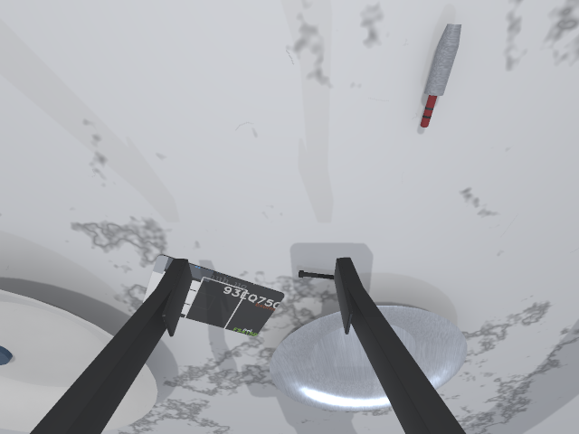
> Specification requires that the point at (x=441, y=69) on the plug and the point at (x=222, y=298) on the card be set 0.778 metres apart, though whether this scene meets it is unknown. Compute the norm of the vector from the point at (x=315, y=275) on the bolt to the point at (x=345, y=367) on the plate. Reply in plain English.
The 3D distance between the point at (x=315, y=275) on the bolt and the point at (x=345, y=367) on the plate comes to 0.114 metres.
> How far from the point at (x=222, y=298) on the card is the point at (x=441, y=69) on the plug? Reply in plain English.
A string stretched from the point at (x=441, y=69) on the plug to the point at (x=222, y=298) on the card would measure 0.178 metres.
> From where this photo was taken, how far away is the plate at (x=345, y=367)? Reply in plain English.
The camera sees the plate at (x=345, y=367) at a depth of 0.246 metres.
